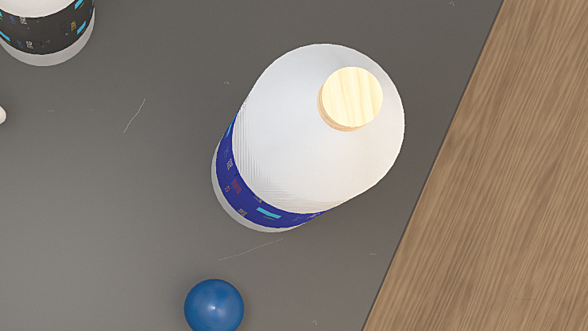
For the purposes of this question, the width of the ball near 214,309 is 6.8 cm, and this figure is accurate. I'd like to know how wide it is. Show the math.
True size = 6.8 cm (your figure)
No estimate is needed, so the answer is 6.8 cm.
